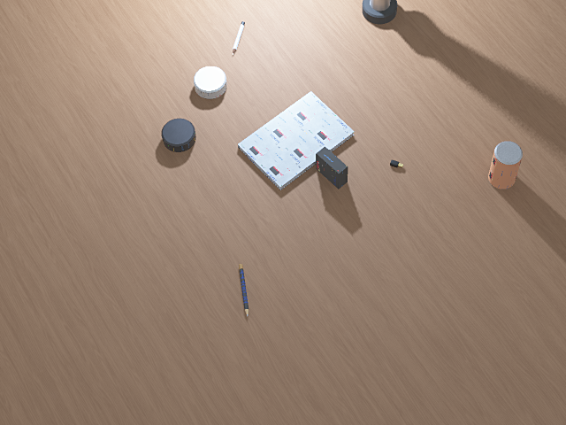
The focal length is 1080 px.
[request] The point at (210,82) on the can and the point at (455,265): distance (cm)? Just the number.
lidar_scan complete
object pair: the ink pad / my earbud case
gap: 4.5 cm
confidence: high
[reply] 79
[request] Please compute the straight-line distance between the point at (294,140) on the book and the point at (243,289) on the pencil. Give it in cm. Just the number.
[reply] 42
